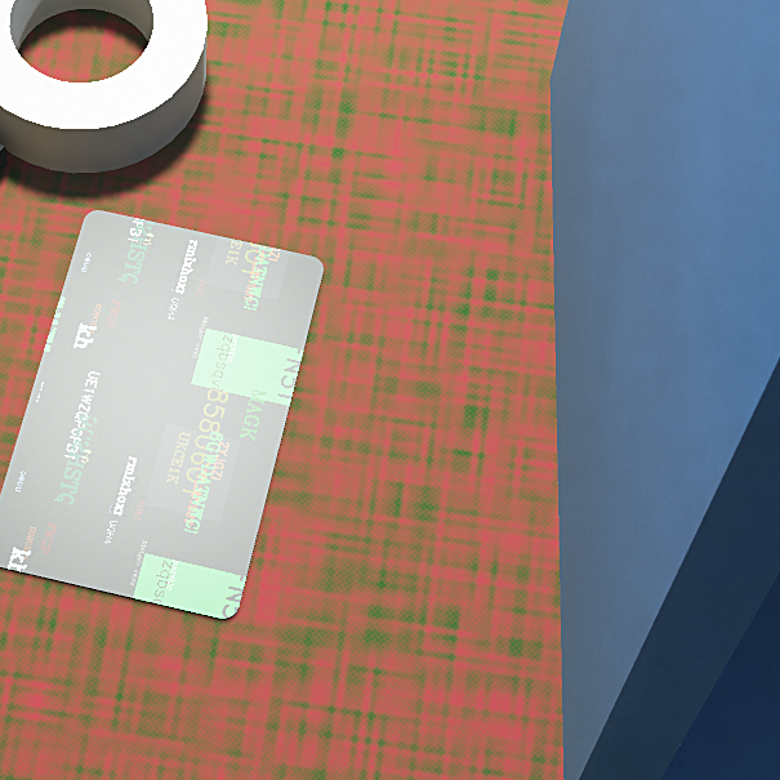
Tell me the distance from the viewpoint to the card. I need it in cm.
About 53.7 cm
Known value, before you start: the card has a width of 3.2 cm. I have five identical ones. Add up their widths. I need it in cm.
16 cm
